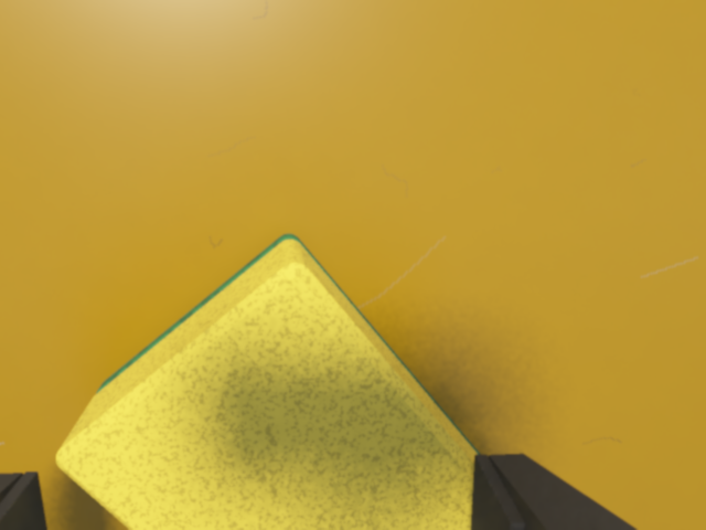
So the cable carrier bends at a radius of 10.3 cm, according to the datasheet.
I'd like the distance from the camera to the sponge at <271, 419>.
9.9 cm
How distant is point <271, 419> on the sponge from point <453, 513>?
4.2 cm
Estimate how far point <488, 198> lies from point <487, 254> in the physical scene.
1.3 cm
